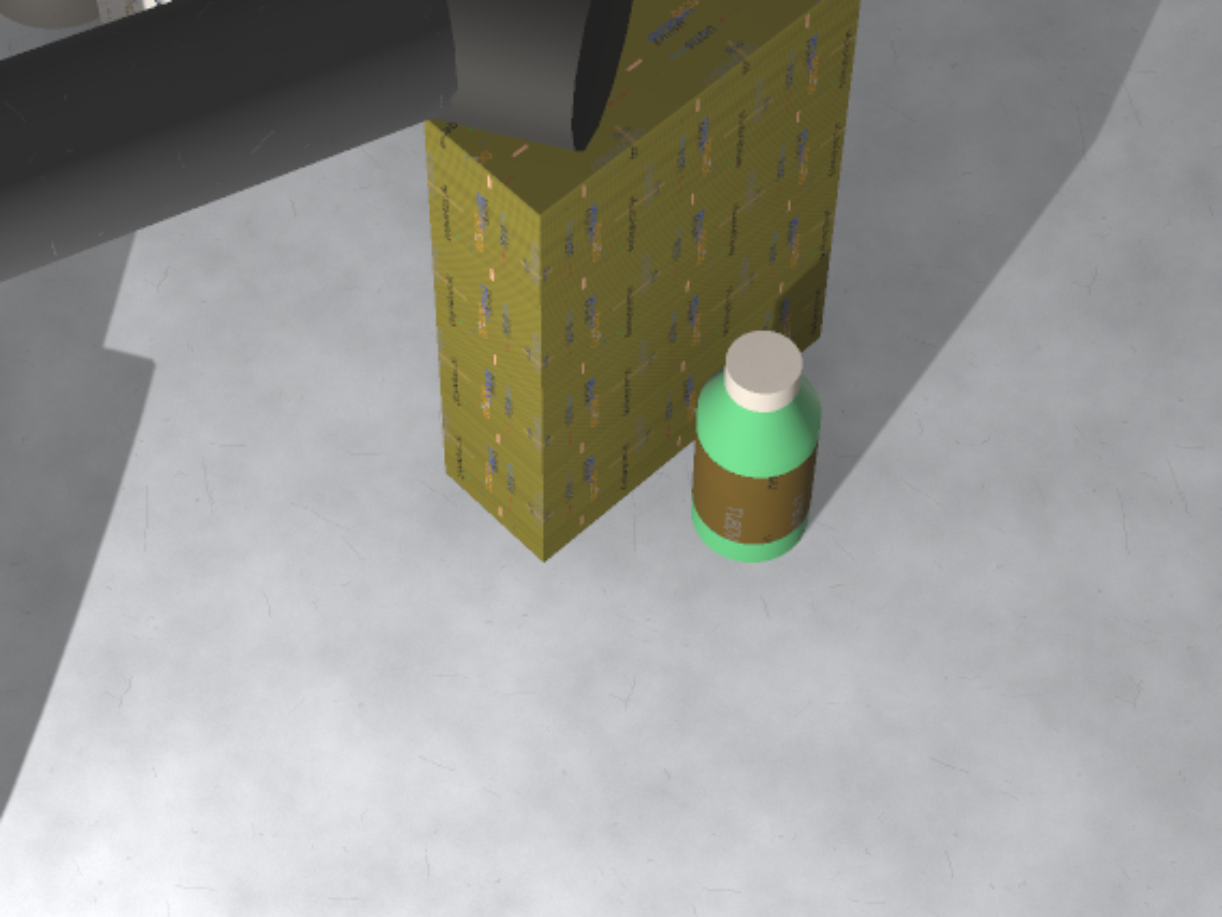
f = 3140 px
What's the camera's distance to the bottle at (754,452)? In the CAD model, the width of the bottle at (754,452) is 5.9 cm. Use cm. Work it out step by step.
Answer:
Physical span ≈ 5.9 cm (your figure)
Opposite edges: (696, 440), (813, 453)
Apparent span = √((813 - 696)² + (453 - 440)²) = 118 px
Depth = focal length × physical span / apparent span = 3140 × 5.9 / 118 = 157.0 cm
